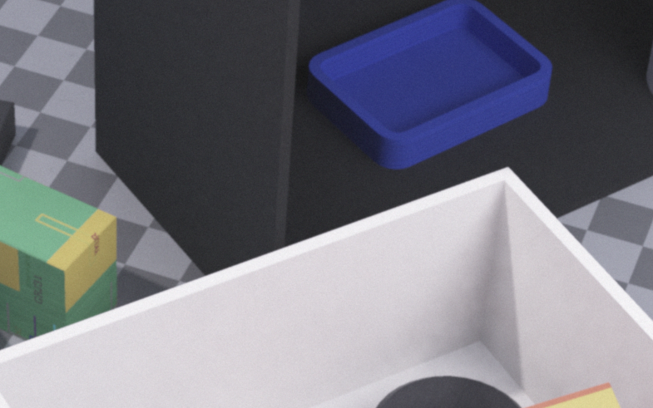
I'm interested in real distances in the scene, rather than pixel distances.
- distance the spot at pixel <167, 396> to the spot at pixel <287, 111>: 15.2cm.
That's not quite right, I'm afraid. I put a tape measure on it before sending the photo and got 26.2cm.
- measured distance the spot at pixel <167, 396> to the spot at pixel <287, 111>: 26.2cm.
